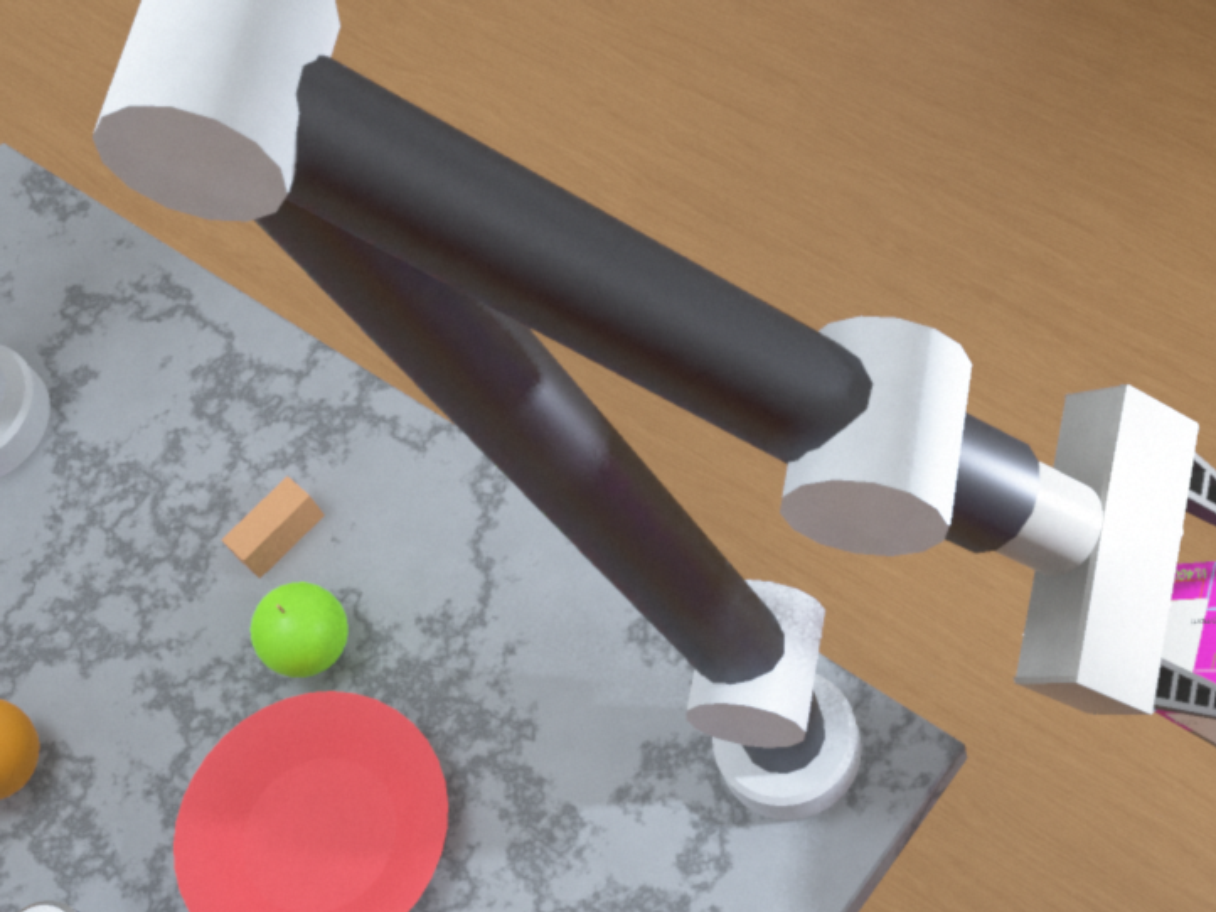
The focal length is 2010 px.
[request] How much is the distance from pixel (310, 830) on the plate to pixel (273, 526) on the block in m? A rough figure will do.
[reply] 0.2
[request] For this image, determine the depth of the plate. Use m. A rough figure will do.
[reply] 1.3
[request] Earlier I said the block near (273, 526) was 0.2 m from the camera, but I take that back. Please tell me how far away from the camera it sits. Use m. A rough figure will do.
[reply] 1.4
